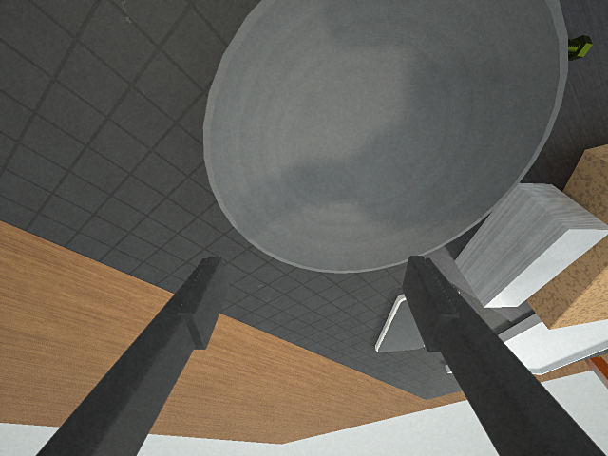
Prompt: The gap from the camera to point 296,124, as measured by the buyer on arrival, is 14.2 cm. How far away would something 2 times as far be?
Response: 28.4 cm

